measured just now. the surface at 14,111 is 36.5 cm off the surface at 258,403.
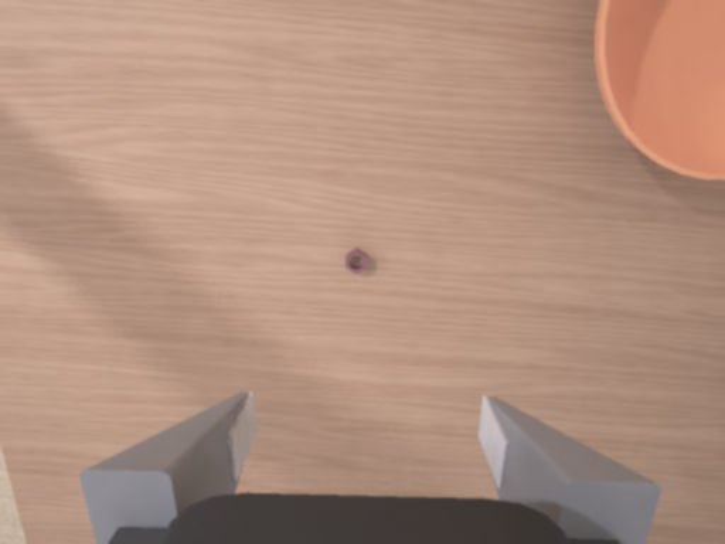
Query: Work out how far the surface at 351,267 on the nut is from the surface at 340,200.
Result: 6.6 cm
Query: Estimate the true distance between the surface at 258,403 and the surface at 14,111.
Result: I'll go with the given 36.5 cm.
